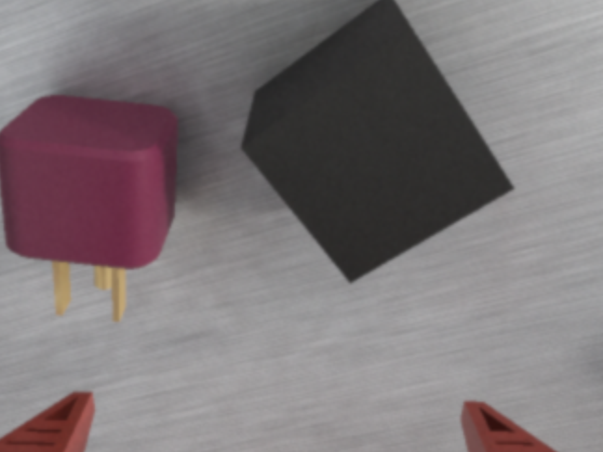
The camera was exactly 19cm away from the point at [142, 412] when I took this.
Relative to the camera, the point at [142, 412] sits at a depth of 19cm.
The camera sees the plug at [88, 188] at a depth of 12cm.
